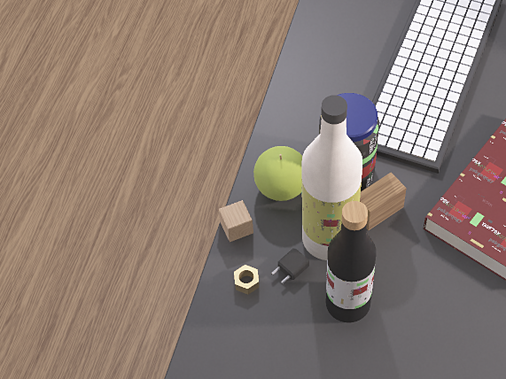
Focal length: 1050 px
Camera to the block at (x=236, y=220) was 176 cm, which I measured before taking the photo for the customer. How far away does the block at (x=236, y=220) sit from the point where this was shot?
176 cm
